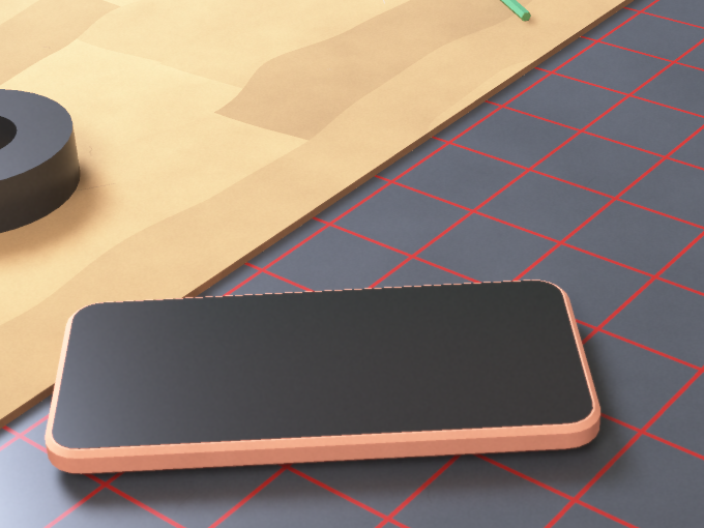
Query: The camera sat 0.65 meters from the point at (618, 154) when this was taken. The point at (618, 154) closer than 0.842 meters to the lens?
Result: yes
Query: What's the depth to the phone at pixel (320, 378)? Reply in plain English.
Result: That's 0.505 meters.
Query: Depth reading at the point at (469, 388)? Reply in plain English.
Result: Depth: 0.498 meters.
